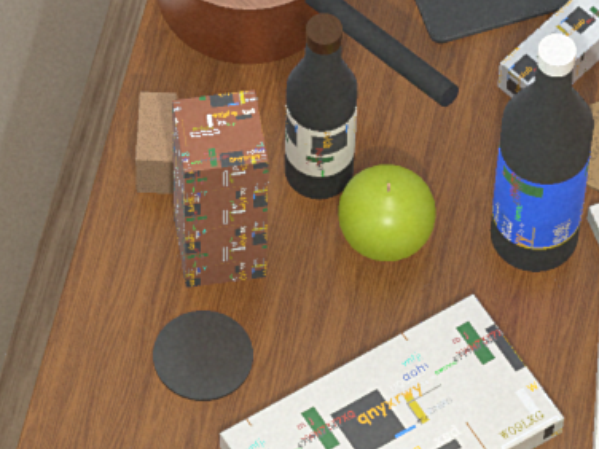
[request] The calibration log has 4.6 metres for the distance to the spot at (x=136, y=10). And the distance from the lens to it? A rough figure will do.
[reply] 4.6 metres.
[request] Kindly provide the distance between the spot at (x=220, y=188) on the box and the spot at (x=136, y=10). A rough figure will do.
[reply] 1.2 metres.
